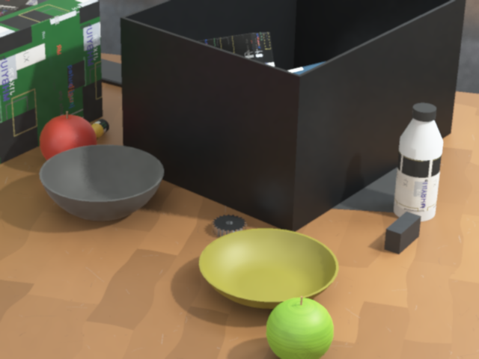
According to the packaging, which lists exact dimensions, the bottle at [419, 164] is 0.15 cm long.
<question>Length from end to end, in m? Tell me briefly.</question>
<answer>About 0.15 m, going by the photo. Is 0.15 cm a typo?</answer>
